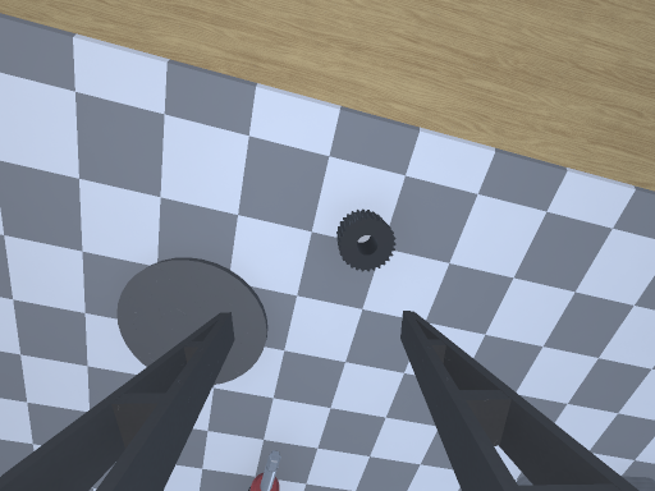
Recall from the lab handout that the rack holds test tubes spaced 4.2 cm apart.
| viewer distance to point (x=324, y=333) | 17.1 cm |
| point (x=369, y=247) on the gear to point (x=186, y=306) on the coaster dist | 11.3 cm |
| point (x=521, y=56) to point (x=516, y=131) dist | 22.5 cm |
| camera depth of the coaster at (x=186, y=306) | 15.9 cm |
